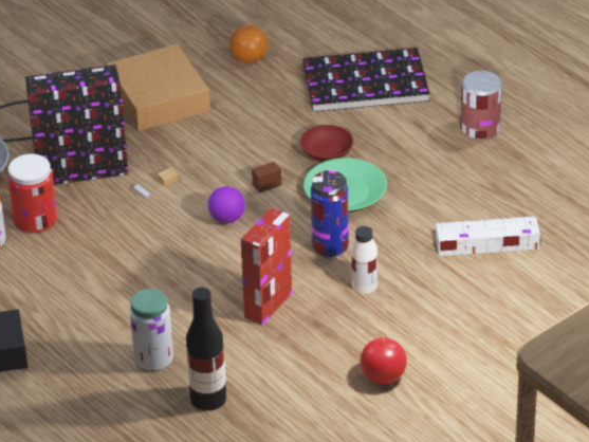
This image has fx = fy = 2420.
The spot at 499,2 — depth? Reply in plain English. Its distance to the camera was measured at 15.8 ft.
The z-distance from the camera to the spot at 499,2 is 15.8 ft.

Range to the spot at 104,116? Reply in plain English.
The range from the camera to the spot at 104,116 is 14.2 ft.

